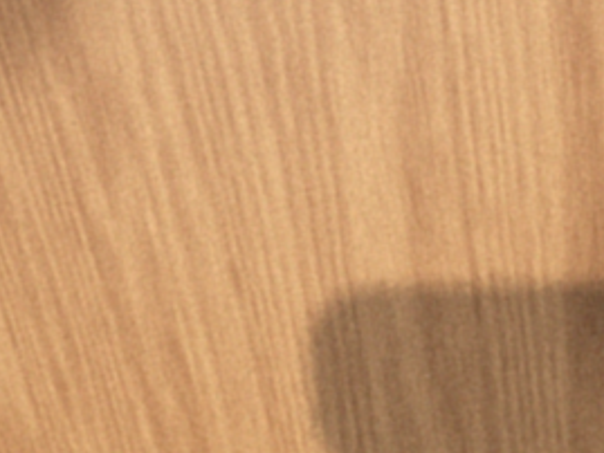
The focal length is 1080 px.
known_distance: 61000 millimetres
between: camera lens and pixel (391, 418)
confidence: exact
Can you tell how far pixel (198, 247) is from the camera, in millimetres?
Its depth is about 215 millimetres.
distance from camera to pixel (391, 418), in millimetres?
About 224 millimetres, going by the photo. Is 61000 millimetres a typo?
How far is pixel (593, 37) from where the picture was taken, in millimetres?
The depth is 193 millimetres.
